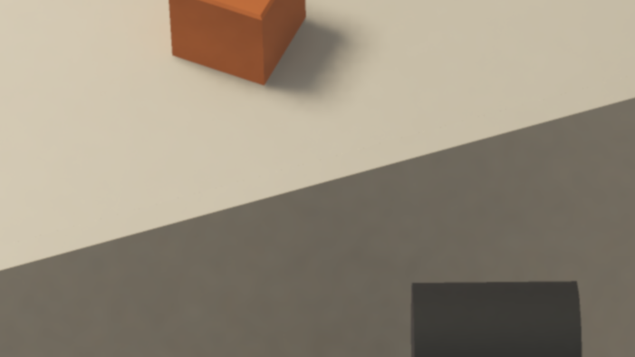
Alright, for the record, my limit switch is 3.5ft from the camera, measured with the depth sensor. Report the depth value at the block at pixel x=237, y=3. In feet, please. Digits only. 4.3
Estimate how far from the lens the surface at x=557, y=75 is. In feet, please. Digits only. 4.4
